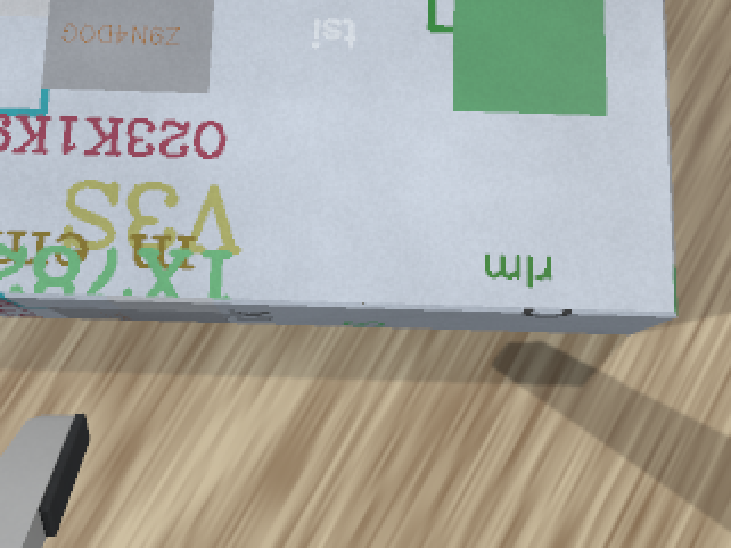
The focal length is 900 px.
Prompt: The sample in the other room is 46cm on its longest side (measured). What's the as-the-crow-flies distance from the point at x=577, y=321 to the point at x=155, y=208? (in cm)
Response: approx. 8.1 centimeters

